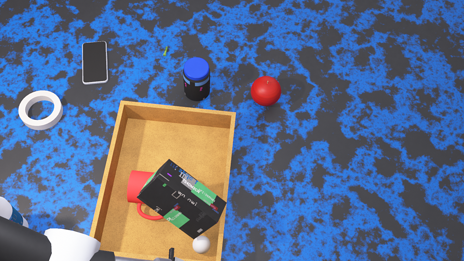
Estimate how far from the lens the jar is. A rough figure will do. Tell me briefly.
Around 131cm.
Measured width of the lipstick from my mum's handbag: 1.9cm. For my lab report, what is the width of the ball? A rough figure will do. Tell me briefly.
About 4cm.
